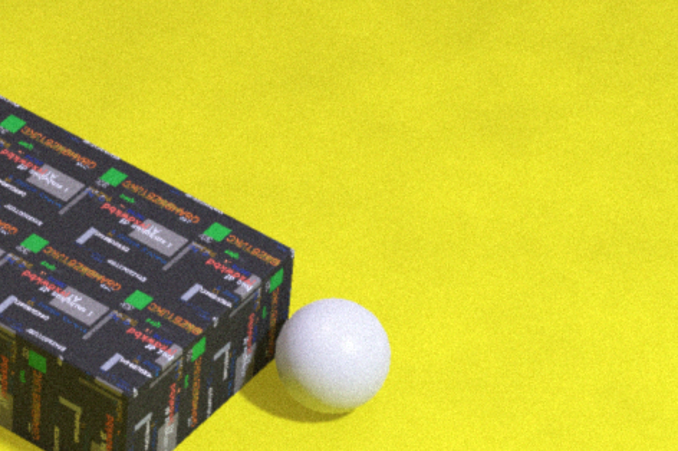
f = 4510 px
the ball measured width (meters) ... 0.06
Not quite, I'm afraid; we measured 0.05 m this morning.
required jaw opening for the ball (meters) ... 0.05
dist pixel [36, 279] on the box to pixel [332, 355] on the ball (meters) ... 0.13
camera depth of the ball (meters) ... 1.99
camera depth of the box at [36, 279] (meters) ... 2
